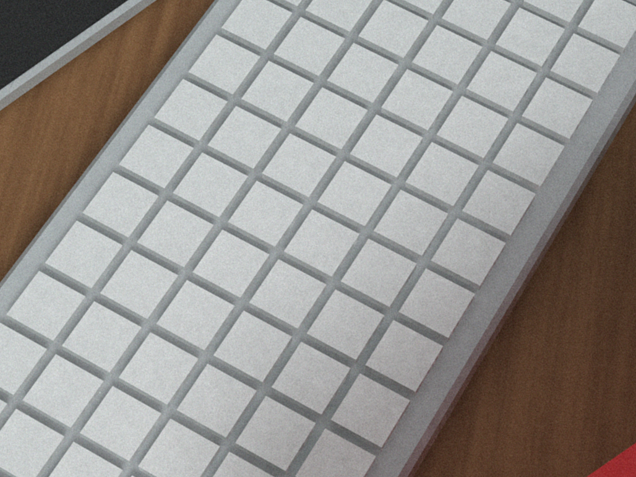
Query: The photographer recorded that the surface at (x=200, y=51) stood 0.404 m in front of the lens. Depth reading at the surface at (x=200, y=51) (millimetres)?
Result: Depth: 404 mm.
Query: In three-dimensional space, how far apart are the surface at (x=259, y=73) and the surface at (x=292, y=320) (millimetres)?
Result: It comes to 64 mm.
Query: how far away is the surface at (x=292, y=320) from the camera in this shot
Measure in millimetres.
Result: The depth is 368 mm.
